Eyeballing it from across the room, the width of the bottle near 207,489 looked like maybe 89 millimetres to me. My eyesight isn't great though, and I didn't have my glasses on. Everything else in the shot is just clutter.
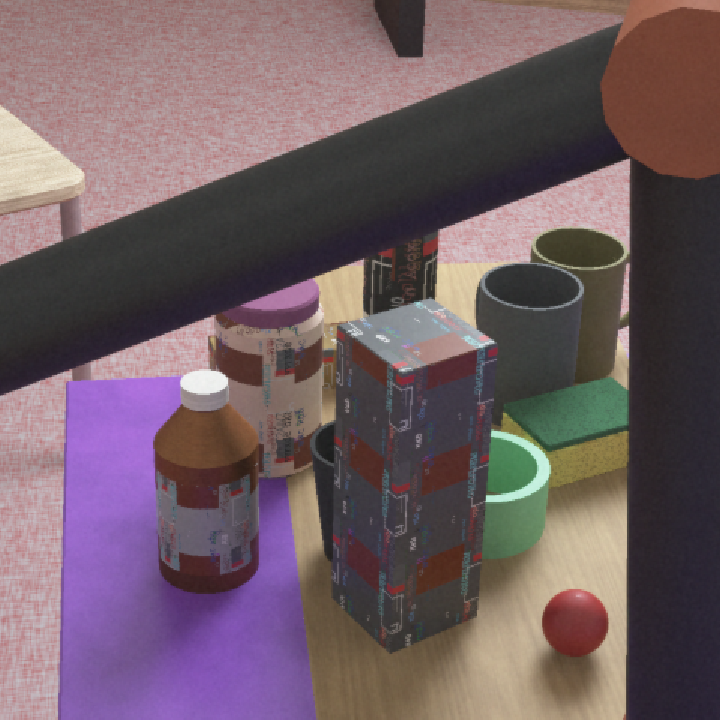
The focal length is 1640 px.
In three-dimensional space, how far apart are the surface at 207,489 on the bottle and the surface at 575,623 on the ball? 248 millimetres.
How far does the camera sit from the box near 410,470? 978 millimetres.
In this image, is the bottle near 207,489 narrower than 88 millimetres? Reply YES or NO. YES.
